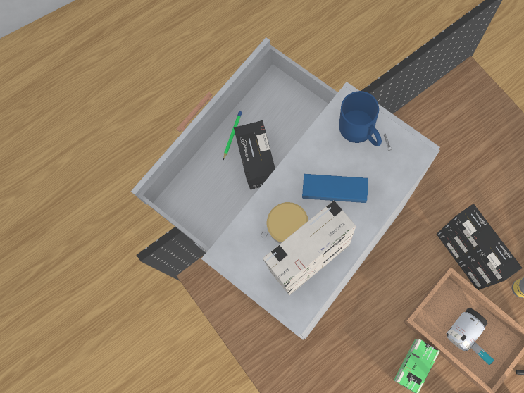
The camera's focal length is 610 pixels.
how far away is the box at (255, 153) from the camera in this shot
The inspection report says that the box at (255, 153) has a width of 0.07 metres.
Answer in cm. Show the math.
True size = 7.0 cm (from the question)
Opposite edges: (242, 158), (270, 151)
Size in the image = sqrt((270 - 242)^2 + (158 - 151)^2) = 29 px
Depth = focal length * true size / size in the image = 610 * 7.0 / 29 = 147.2 cm
